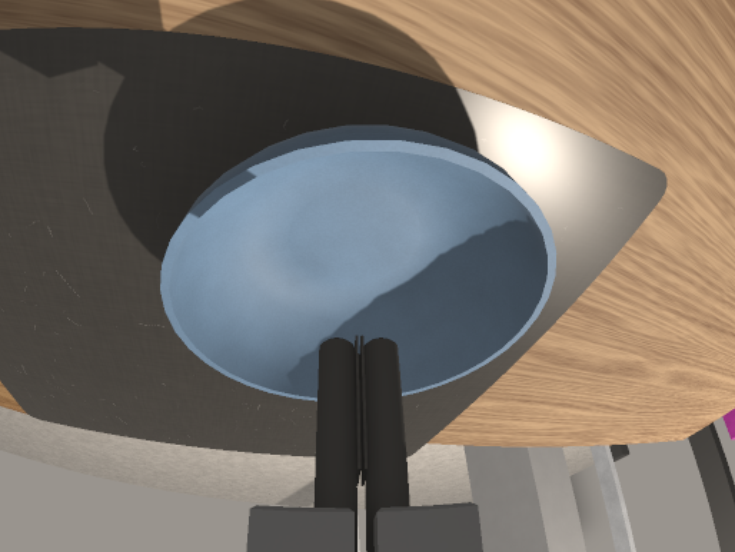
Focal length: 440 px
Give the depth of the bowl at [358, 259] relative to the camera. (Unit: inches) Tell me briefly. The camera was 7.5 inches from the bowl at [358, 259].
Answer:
7.5 inches.
